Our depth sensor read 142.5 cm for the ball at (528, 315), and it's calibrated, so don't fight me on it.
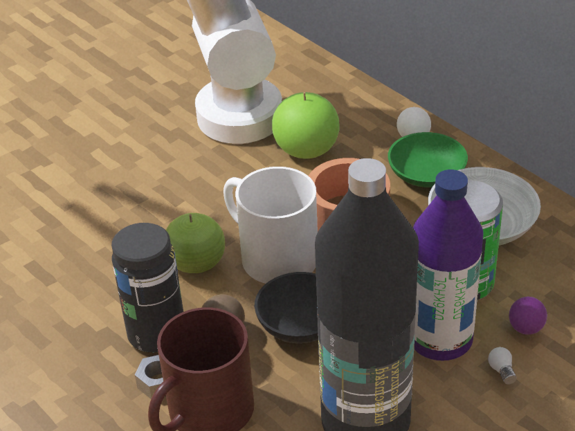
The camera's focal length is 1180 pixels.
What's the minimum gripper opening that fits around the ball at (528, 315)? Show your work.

Depth ≈ 142.5 cm (given)
Edges: (514, 302), (541, 328)
Size in the image = √((541 - 514)² + (328 - 302)²) = 37 px
True size = depth × size in the image / focal length = 142.5 × 37 / 1180 = 4.5 cm
